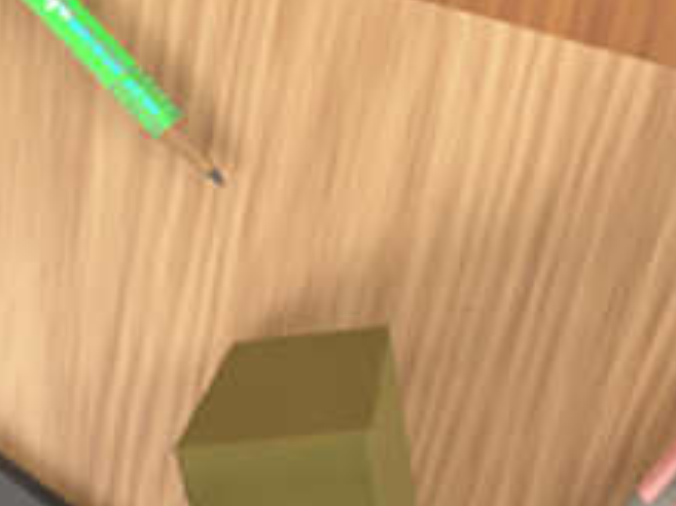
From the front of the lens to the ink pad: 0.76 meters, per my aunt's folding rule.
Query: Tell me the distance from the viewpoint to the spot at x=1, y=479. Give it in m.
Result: 0.216 meters
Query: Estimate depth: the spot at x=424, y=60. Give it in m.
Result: 0.183 meters
